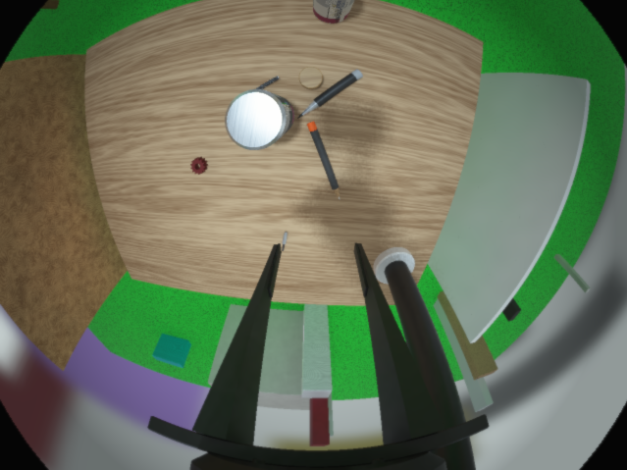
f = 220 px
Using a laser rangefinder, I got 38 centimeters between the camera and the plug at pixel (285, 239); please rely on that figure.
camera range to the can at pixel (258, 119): 18.1 centimeters
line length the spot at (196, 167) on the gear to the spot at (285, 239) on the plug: 19.4 centimeters
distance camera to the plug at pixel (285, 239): 38 centimeters
